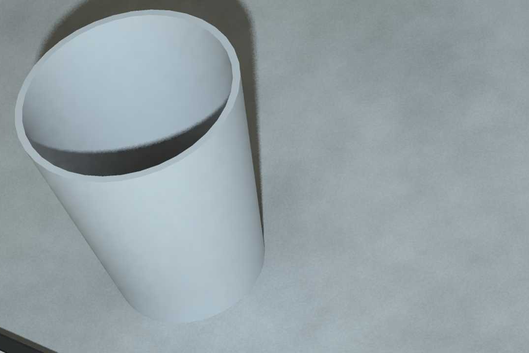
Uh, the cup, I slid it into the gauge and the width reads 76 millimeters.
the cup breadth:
76 millimeters
